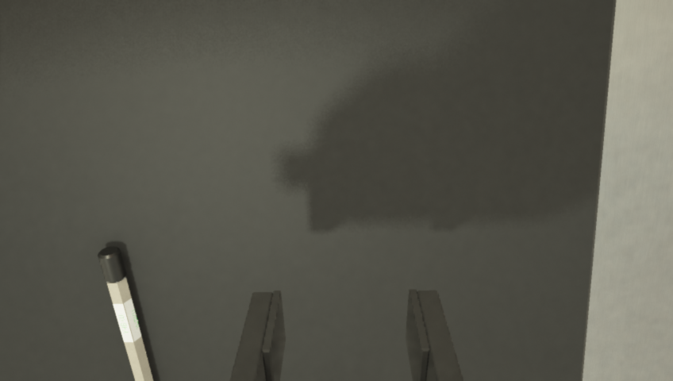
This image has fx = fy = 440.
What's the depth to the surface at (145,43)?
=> roughly 0.158 m
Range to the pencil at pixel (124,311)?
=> roughly 0.204 m
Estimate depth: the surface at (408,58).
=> roughly 0.16 m
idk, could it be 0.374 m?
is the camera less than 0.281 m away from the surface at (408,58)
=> yes
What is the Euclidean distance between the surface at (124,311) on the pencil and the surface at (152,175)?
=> roughly 0.069 m
